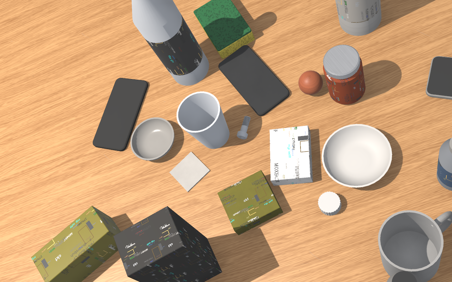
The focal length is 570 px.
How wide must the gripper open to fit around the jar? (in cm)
approx. 6.1 centimeters

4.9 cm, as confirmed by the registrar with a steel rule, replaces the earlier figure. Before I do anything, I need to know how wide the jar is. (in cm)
4.9 centimeters

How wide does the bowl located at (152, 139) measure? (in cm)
approx. 6.9 centimeters

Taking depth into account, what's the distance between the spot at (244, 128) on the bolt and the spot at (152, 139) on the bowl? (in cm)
approx. 14.7 centimeters

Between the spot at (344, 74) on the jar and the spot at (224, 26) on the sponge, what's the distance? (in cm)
approx. 23.7 centimeters

